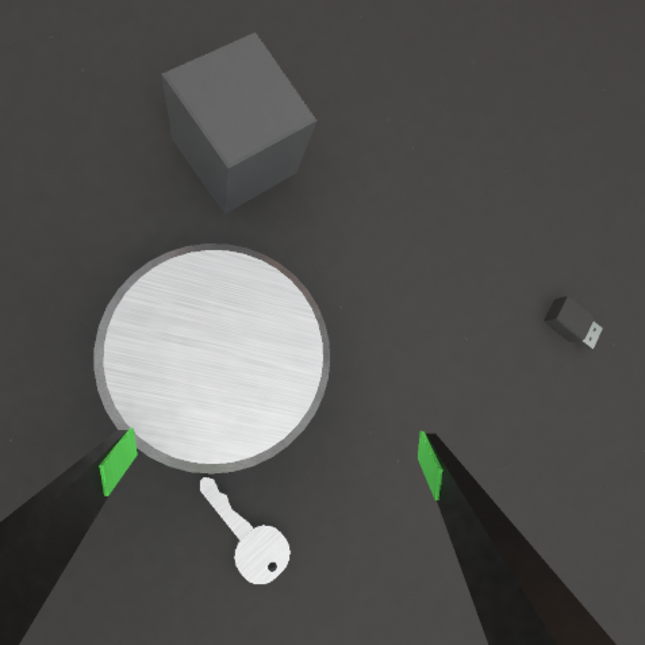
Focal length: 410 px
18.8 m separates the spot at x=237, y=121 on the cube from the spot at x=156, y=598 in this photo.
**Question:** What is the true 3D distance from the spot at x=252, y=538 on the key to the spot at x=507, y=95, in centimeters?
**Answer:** 27.5 centimeters

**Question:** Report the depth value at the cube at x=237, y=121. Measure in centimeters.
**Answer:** 15.3 centimeters

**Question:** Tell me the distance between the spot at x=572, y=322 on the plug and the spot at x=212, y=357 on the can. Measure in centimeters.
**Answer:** 18.8 centimeters

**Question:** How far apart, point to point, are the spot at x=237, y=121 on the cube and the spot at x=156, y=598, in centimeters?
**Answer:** Roughly 18.8 centimeters. The 18.8 m figure must have the wrong number or unit.

